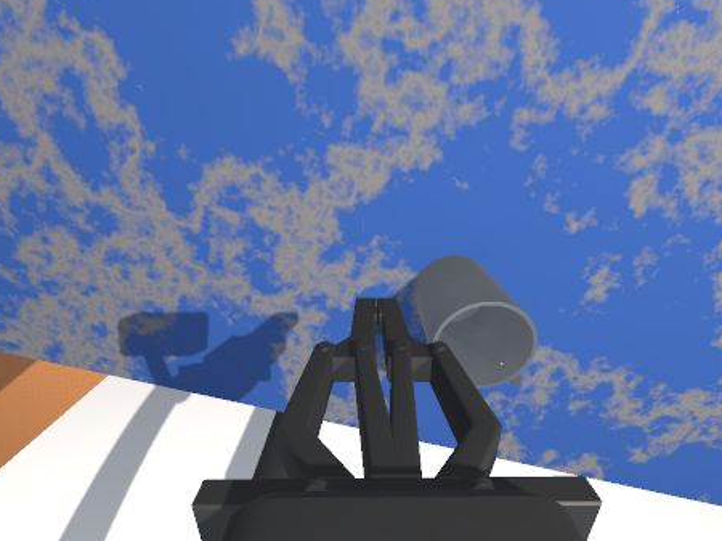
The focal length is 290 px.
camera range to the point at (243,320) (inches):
12.3
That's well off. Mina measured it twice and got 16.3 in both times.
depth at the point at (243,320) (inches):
16.3
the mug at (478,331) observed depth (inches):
14.3
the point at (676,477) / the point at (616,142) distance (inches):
23.7
